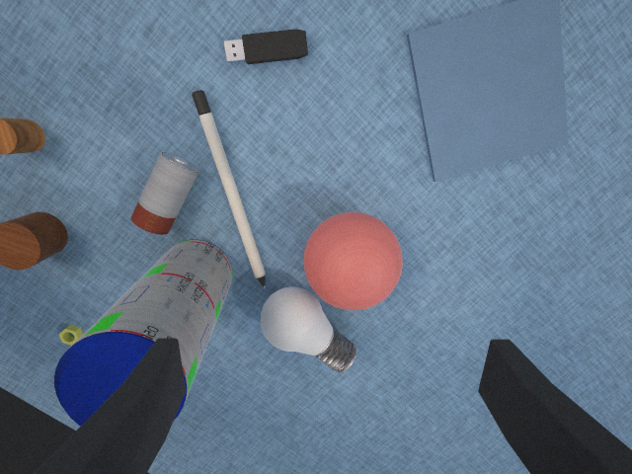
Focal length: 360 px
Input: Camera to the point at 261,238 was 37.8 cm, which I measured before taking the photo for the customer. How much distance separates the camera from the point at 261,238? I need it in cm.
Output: 37.8
